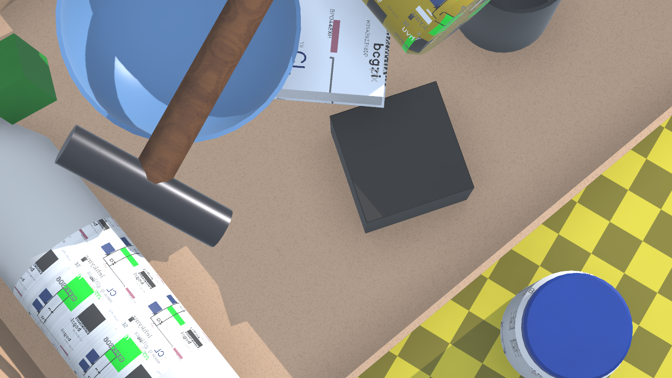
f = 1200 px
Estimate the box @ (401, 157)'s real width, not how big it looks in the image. 8.4 centimeters.
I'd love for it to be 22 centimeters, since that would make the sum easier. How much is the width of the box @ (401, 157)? 8.4 centimeters.
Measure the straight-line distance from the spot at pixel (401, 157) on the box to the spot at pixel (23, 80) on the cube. 27 centimeters.
